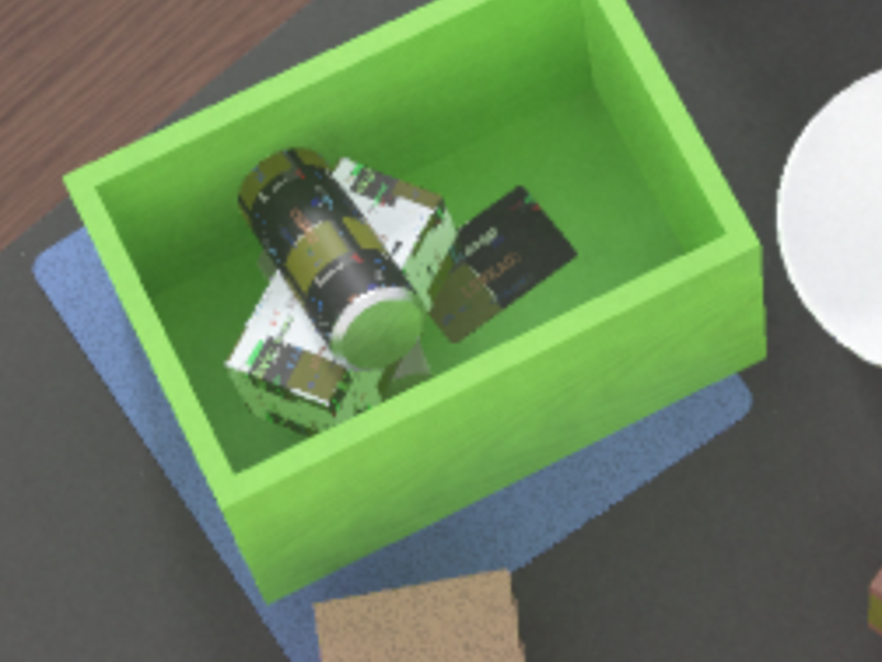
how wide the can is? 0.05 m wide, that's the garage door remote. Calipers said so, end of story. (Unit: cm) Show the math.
Distance from the camera: about 207.4 cm
Edge pixels: (291, 285), (373, 231)
Size in pixels = sqrt((373 - 291)^2 + (285 - 231)^2) = 98 px
Focal length: about 4030 px
True size = distance from the camera * size in pixels / focal length = 207.4 * 98 / 4030 = 5.0 cm
